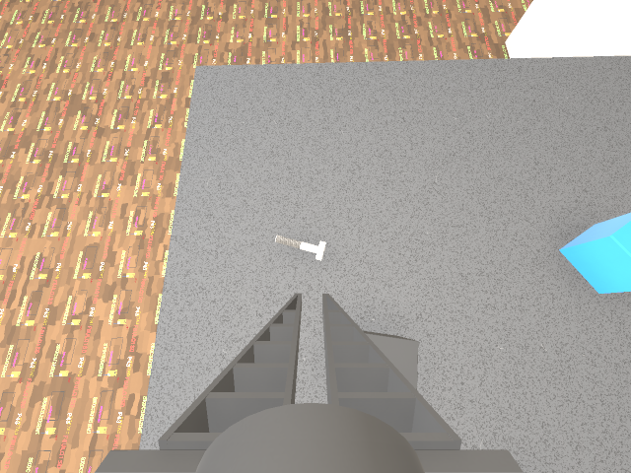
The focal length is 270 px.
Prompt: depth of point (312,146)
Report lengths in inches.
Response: 12.4 in

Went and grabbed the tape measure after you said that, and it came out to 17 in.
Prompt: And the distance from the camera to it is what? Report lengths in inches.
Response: 17 in

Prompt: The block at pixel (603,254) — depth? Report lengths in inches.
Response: 12.8 in

